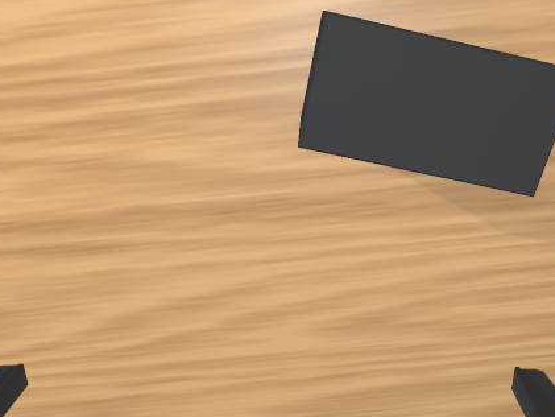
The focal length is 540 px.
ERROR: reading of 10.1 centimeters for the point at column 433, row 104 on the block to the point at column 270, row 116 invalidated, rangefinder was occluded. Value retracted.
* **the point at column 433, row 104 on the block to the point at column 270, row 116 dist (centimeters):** 9
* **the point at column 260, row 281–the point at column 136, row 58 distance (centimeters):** 12.4
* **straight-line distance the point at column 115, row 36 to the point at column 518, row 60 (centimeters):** 17
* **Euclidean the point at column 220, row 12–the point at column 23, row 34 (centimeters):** 8.8
